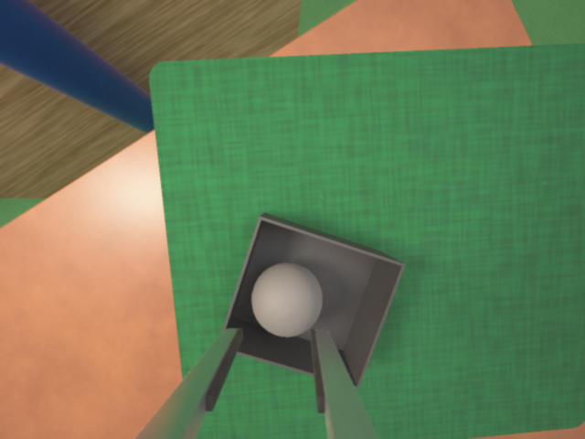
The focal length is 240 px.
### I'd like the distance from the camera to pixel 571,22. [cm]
97 centimetres

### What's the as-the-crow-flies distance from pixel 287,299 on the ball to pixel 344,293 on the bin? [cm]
9.3 centimetres

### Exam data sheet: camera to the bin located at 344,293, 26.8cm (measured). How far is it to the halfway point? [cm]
13.4 centimetres

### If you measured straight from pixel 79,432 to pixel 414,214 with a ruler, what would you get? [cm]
44.7 centimetres

